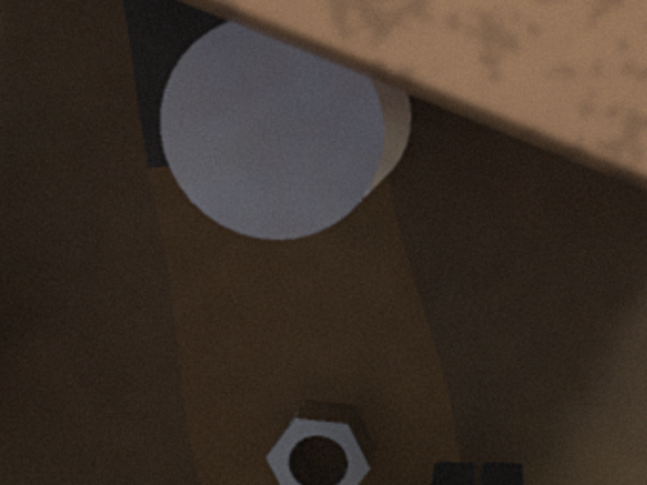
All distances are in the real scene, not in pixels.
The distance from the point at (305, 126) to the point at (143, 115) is 51 millimetres.
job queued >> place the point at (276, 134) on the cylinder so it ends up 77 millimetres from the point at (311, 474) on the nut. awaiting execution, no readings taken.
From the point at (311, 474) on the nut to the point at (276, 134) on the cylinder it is 72 millimetres.
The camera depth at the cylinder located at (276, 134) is 106 millimetres.
